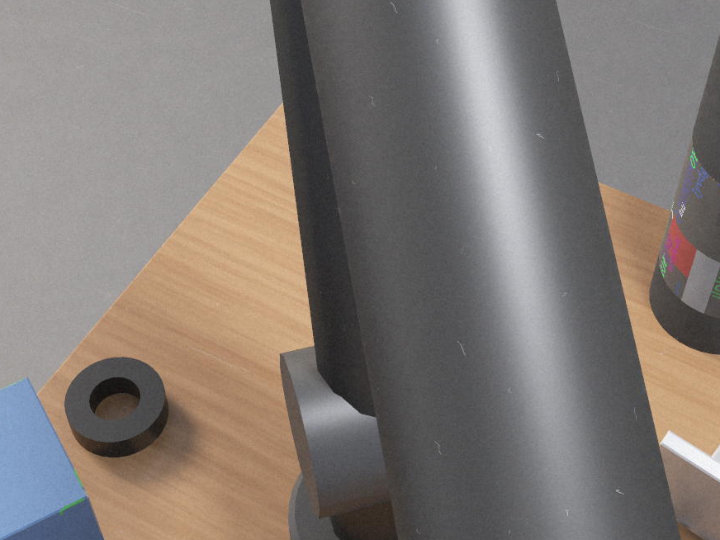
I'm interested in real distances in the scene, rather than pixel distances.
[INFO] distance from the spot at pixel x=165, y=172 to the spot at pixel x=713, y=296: 129.7 cm
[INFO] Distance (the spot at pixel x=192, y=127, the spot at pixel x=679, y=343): 130.4 cm
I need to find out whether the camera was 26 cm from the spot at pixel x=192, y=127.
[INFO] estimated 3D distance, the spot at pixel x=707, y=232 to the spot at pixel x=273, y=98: 137.5 cm
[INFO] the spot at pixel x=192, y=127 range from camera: 206 cm
